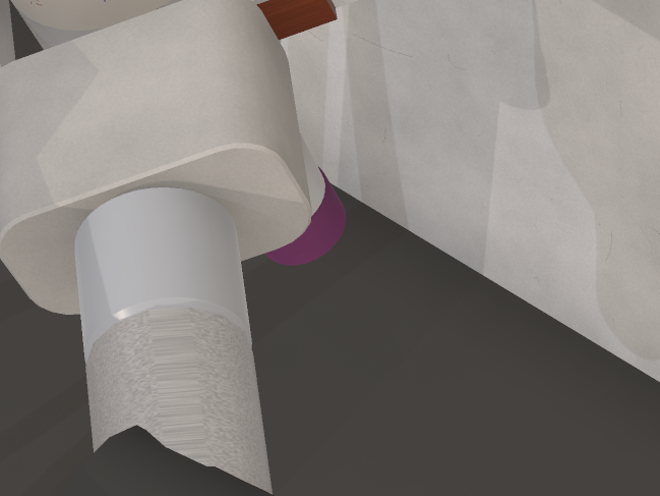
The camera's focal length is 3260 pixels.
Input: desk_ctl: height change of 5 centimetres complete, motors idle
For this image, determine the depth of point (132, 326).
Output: Roughly 82.7 centimetres.
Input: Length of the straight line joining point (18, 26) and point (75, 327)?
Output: Roughly 17.6 centimetres.
